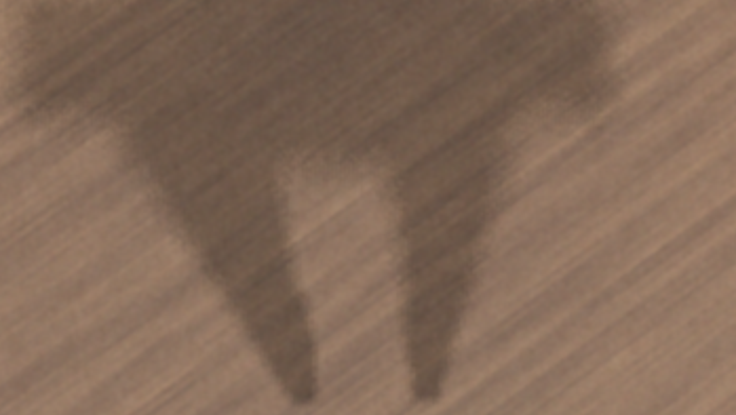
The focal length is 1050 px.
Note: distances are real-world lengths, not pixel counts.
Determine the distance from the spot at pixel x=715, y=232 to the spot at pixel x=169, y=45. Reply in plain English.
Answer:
Just about 11.4 centimeters.
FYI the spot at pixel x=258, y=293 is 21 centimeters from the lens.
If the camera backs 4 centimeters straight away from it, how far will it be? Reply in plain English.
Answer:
That comes to 25 centimeters.
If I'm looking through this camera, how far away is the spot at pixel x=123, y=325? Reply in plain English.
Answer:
That's 21 centimeters.
